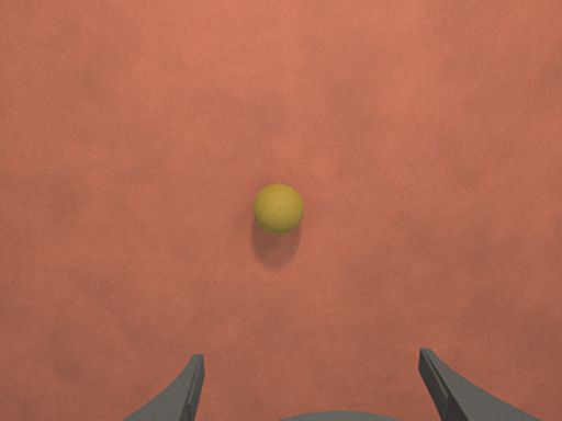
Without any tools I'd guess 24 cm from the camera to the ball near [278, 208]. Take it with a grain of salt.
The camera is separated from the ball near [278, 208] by 32 cm.
